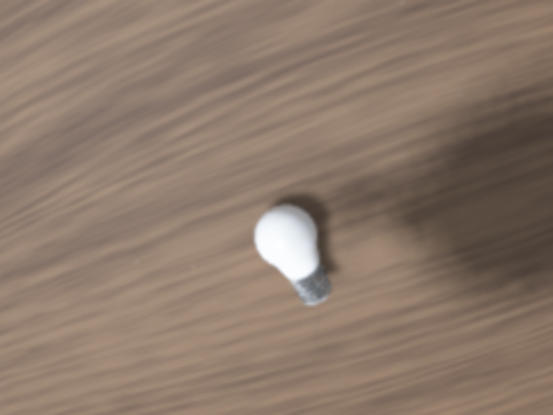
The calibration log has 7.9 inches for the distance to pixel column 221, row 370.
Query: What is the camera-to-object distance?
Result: Based on your figure, 7.9 inches.
